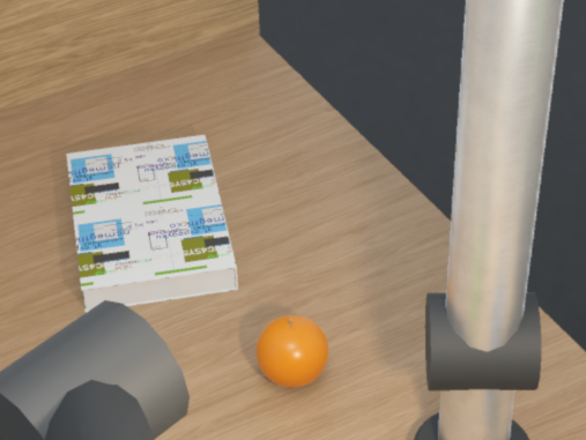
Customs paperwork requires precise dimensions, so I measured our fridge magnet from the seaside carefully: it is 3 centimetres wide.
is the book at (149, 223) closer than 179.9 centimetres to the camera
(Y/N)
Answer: Y
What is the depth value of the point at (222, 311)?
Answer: 147 centimetres
